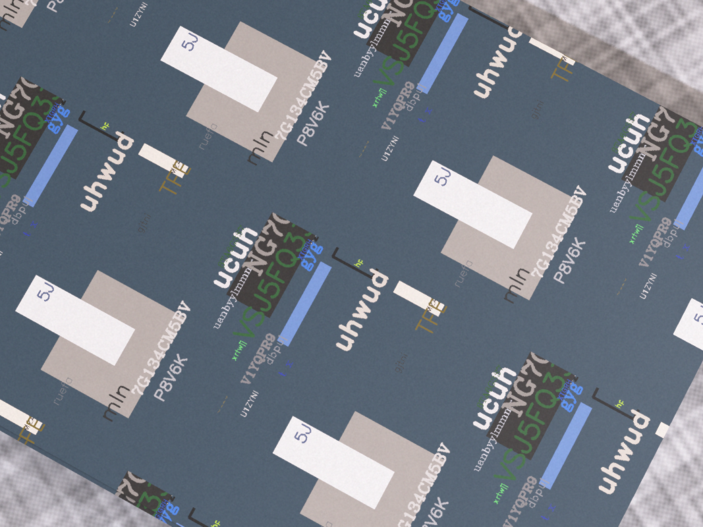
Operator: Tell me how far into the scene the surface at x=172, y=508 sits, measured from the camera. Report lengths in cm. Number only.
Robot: 26.4
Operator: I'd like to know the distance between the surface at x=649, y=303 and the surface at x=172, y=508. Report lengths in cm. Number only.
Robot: 10.2
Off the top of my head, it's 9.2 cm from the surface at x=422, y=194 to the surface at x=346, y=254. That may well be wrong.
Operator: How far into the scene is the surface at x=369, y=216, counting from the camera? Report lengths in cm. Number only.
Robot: 27.2
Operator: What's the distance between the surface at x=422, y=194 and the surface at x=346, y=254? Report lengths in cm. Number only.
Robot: 2
